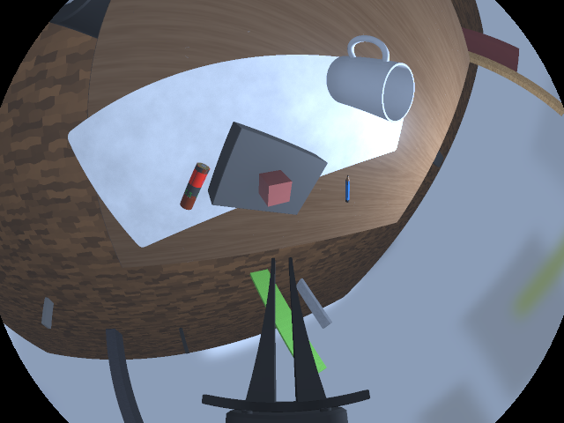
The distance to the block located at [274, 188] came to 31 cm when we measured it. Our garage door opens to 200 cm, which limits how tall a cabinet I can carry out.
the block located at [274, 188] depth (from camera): 31 cm
